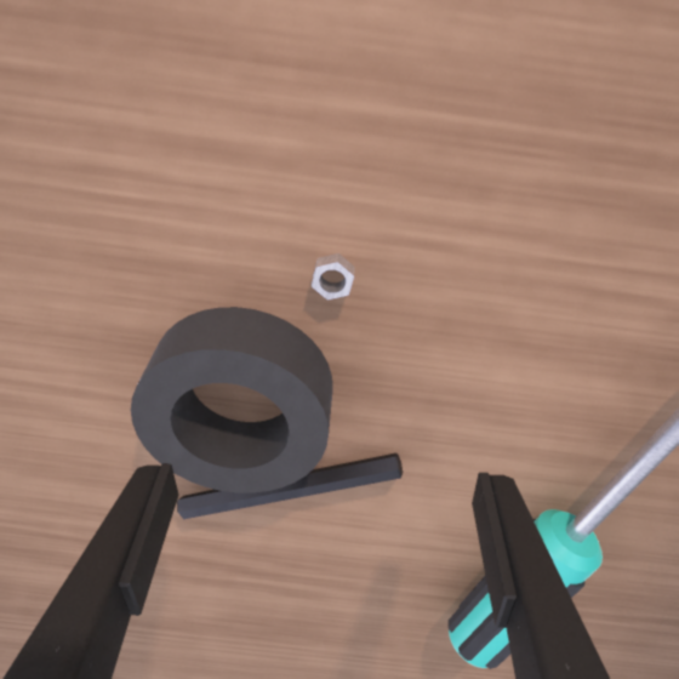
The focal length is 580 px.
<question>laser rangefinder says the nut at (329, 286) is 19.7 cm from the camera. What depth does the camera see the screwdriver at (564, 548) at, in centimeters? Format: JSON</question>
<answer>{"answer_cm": 24}</answer>
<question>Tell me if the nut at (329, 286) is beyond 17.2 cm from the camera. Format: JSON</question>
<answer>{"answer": true}</answer>
